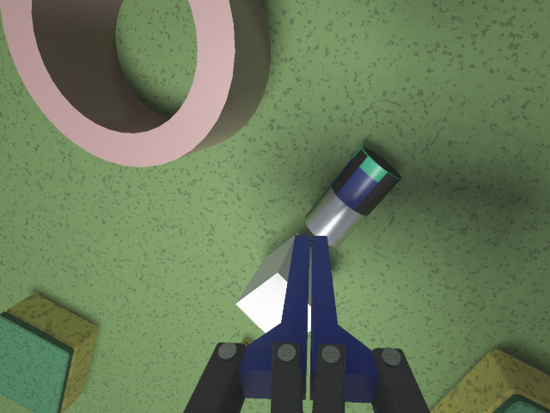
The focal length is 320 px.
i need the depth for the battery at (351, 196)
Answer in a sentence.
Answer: Along the camera's viewing axis, the battery at (351, 196) is 15.3 centimeters out.
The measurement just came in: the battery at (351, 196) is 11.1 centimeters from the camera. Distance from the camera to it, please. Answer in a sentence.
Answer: The depth of the battery at (351, 196) is 11.1 centimeters.
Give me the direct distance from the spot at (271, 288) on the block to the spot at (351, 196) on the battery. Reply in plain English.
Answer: Straight-line distance, the spot at (271, 288) on the block to the spot at (351, 196) on the battery: 4.4 centimeters.
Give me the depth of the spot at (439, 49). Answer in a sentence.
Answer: Measured from the camera, the spot at (439, 49) is 10.4 centimeters away.
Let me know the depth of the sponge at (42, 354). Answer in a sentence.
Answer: The sponge at (42, 354) has a depth from the camera of 18.8 centimeters.
